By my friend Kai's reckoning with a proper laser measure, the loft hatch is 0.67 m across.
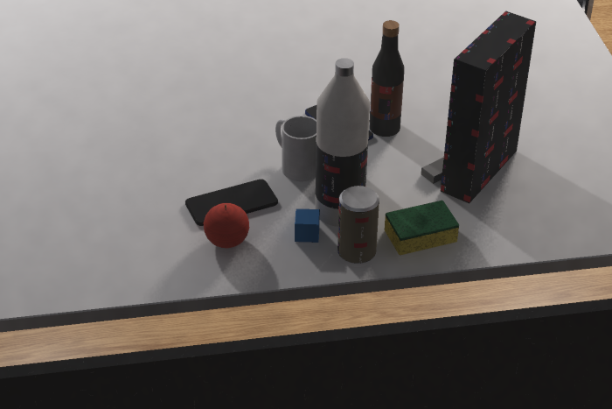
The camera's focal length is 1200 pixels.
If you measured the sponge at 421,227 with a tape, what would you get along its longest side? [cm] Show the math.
Distance ≈ 205.5 cm
Edges: (387, 235), (455, 220)
Size in pixels = √((455 - 387)² + (235 - 220)²) = 70 px
Physical size = distance × size in pixels / focal length = 205.5 × 70 / 1200 = 12.0 cm
